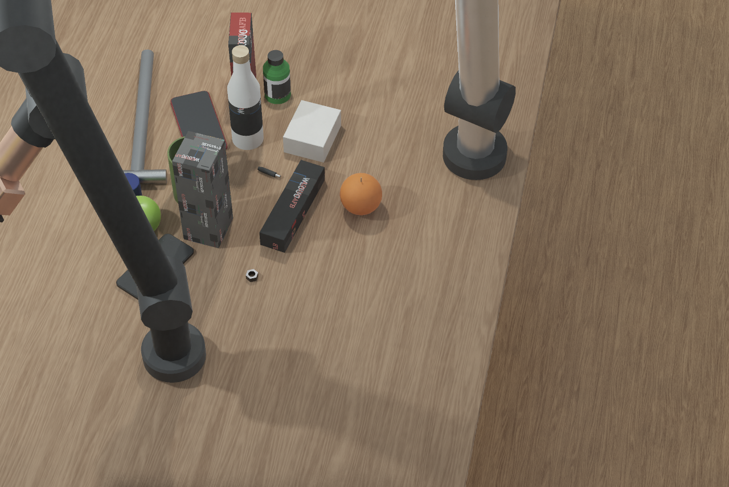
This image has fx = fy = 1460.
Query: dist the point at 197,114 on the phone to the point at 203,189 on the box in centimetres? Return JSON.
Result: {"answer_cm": 35}
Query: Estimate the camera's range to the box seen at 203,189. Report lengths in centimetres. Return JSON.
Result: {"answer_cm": 249}
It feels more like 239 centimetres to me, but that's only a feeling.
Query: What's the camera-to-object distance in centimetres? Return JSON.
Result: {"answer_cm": 249}
